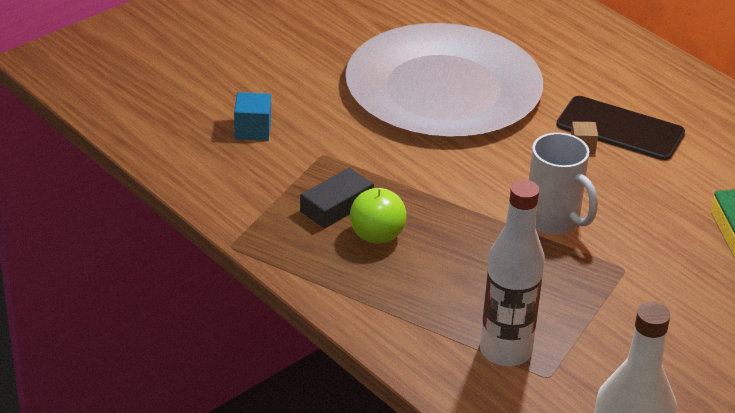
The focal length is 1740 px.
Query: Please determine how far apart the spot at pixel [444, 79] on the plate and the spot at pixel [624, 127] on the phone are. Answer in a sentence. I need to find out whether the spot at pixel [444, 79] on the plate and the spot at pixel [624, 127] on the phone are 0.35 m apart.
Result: A string stretched from the spot at pixel [444, 79] on the plate to the spot at pixel [624, 127] on the phone would measure 0.26 m.
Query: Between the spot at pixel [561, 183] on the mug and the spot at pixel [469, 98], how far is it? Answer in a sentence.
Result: In the real scene, the spot at pixel [561, 183] on the mug and the spot at pixel [469, 98] are separated by 0.3 m, point to point.
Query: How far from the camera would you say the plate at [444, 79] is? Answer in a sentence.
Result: The plate at [444, 79] is at a depth of 2.38 m.
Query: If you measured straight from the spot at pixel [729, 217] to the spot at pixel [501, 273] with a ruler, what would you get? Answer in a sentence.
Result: Measured in 3D, the distance from the spot at pixel [729, 217] to the spot at pixel [501, 273] is 0.39 m.
